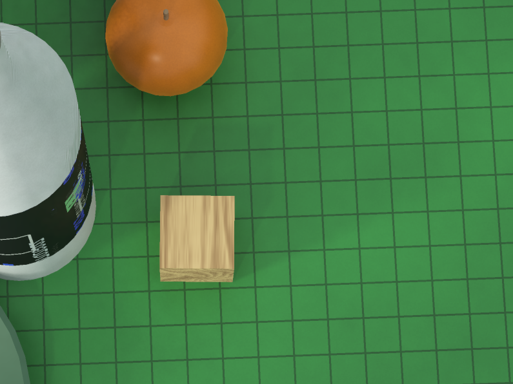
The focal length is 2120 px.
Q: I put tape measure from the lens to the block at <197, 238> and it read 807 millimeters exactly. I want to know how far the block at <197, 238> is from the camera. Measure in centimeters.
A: 80.7 centimeters
